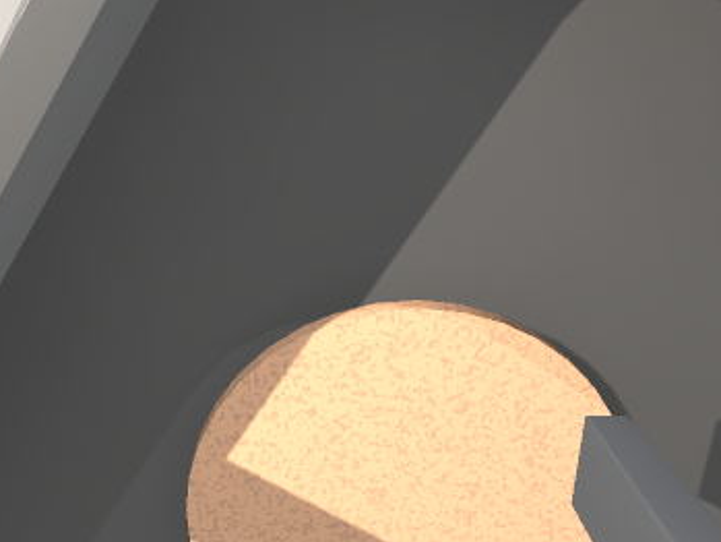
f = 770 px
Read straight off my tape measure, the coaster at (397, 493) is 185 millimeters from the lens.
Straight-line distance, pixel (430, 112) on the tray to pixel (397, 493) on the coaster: 88 millimeters.
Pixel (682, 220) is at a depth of 174 millimeters.
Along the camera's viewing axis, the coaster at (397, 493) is 185 millimeters out.
